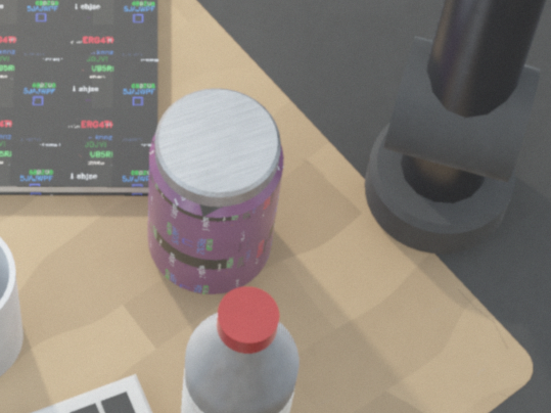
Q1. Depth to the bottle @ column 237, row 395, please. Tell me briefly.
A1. I'd estimate 90.1 cm.

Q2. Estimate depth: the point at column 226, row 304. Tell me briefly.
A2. Approximately 87.4 cm.

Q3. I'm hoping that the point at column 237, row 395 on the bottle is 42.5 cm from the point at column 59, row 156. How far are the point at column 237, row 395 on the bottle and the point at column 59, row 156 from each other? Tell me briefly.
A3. roughly 26.3 cm

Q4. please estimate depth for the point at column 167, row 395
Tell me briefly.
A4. 104.7 cm, roughly.

